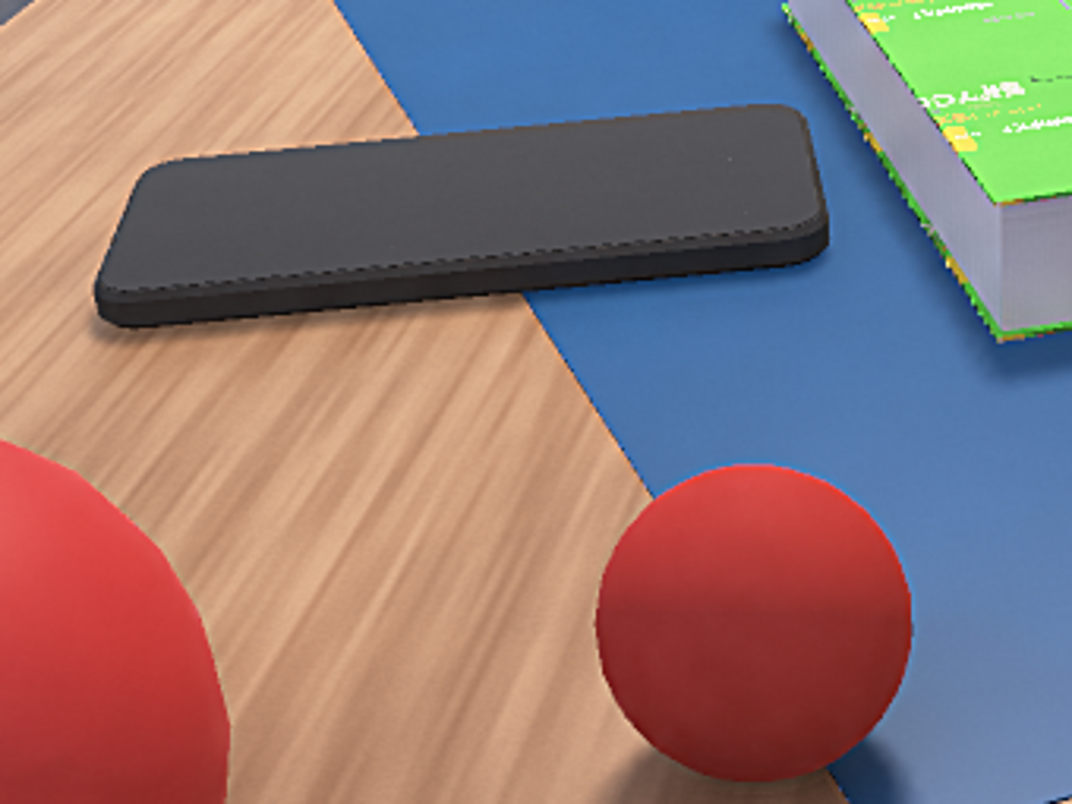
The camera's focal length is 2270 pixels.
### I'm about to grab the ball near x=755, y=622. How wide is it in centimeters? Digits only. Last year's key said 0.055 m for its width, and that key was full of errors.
4.1

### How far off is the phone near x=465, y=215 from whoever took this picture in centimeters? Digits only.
46.2

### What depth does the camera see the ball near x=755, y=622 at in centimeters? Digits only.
28.6

